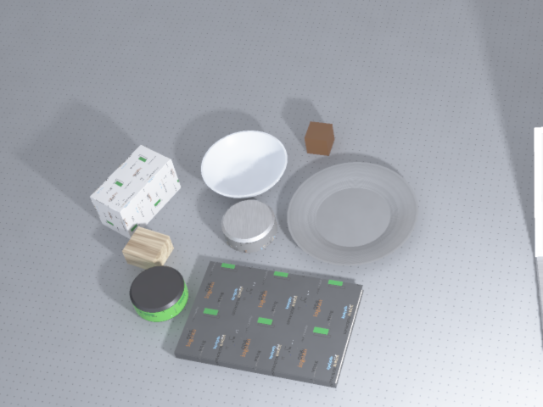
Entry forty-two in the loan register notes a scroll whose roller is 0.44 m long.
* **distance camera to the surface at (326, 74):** 1.81 m
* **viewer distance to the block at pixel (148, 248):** 1.58 m
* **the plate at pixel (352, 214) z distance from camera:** 1.6 m
